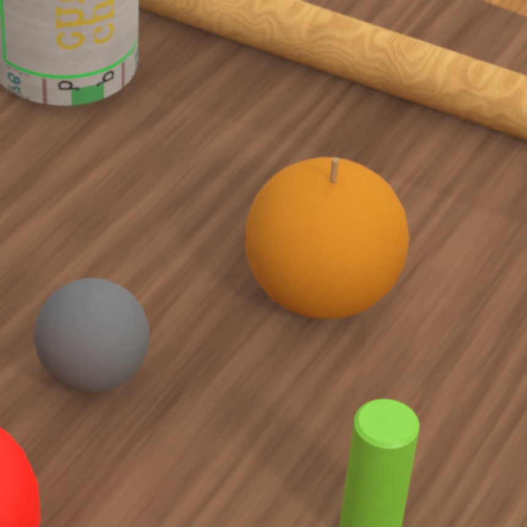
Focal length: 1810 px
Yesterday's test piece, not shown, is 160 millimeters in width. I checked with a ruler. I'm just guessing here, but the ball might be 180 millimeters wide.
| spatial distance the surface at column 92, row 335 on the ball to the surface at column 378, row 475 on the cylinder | 112 millimeters. |
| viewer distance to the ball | 608 millimeters. |
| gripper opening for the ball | 39 millimeters. |
